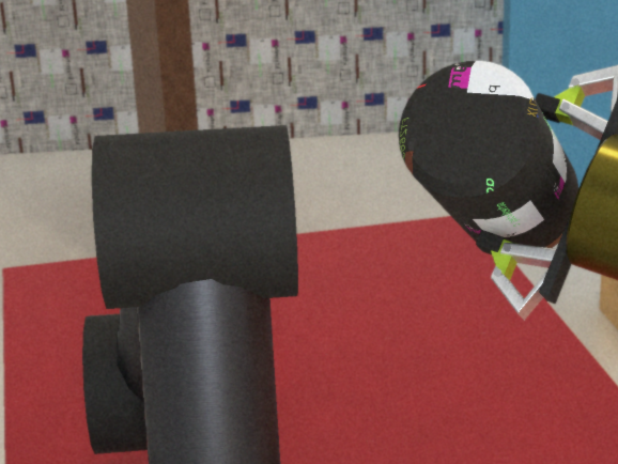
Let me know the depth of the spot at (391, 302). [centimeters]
about 141.8 cm

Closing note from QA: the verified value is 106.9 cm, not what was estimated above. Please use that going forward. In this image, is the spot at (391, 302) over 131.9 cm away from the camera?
nope

